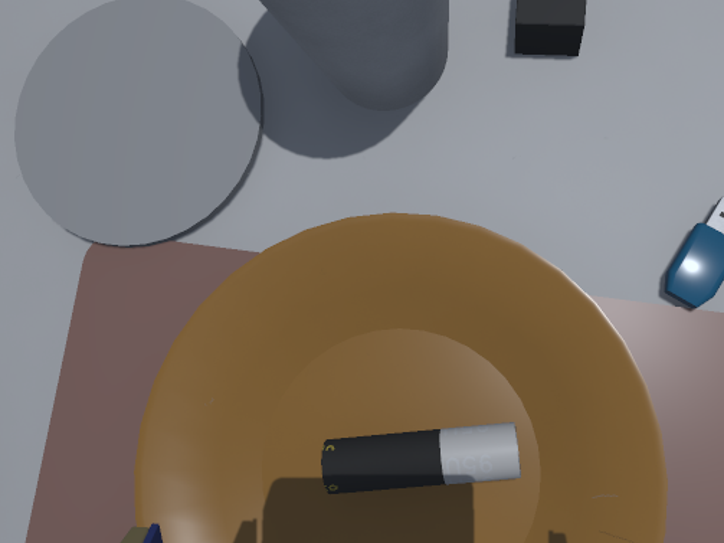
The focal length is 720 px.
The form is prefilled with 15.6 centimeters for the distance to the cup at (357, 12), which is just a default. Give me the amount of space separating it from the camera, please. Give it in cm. 19.2
